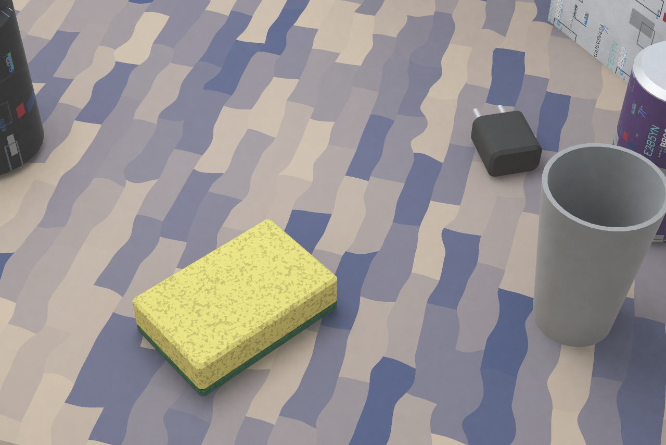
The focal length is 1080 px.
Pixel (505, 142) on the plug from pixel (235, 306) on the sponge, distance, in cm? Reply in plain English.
Measured point to point, pixel (505, 142) on the plug and pixel (235, 306) on the sponge are 23.5 centimeters apart.

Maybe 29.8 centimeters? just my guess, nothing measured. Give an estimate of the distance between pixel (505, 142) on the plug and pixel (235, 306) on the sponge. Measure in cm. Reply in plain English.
A straight line from pixel (505, 142) on the plug to pixel (235, 306) on the sponge would be 23.5 centimeters long.

